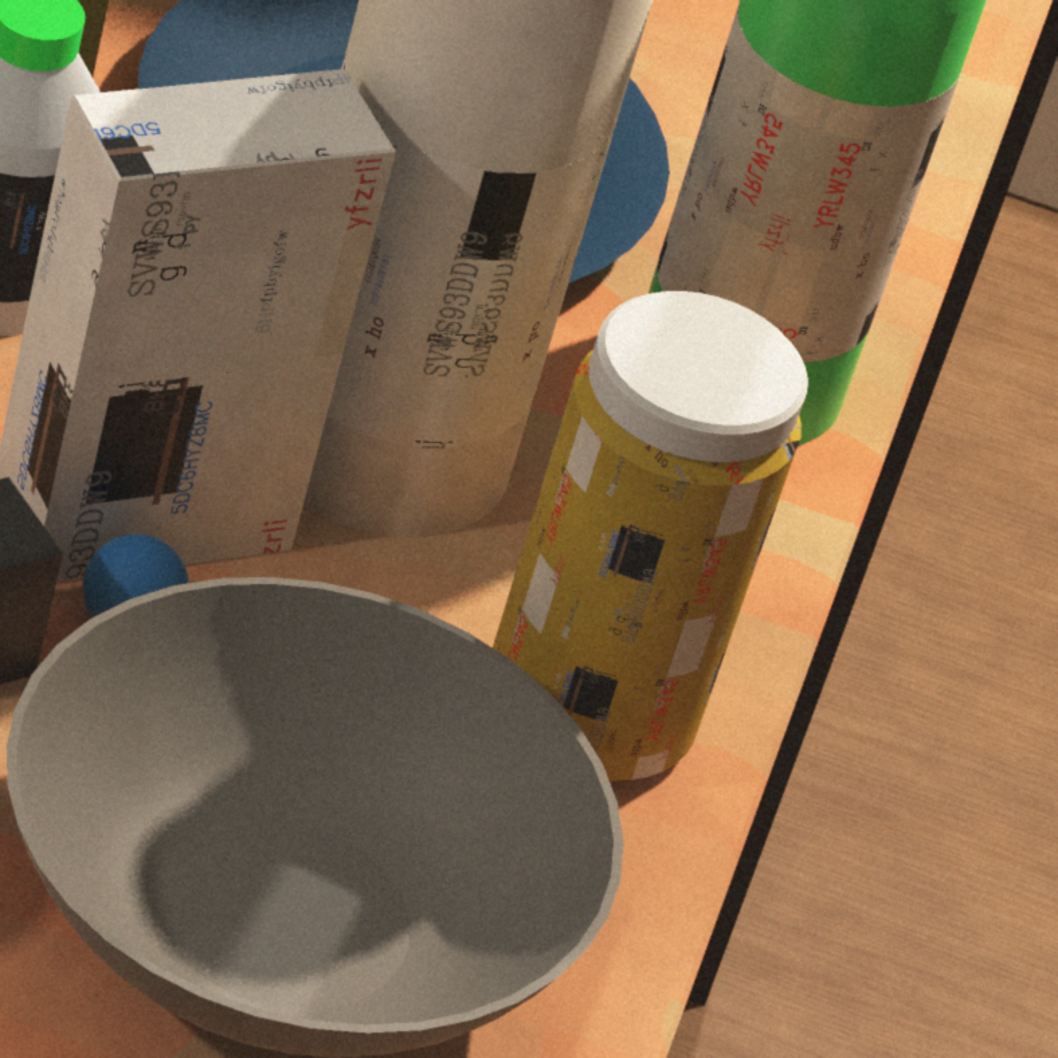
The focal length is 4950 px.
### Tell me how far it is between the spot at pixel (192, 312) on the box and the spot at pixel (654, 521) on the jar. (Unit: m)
0.16

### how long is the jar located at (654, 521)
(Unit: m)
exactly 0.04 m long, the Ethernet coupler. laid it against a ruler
0.14

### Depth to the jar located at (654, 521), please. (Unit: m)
1.48

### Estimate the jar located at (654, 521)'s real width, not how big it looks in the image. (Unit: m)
0.07

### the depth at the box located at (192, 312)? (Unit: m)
1.52

